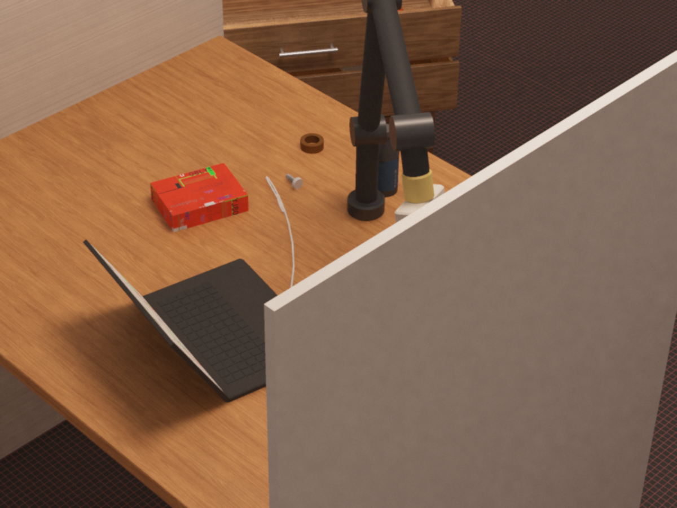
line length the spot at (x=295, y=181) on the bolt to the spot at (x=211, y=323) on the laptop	0.5 meters
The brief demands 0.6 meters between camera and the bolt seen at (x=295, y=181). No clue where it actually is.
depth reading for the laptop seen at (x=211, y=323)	2.9 meters
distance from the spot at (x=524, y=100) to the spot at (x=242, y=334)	2.5 meters
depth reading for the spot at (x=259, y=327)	2.9 meters
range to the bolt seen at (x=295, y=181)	3.2 meters
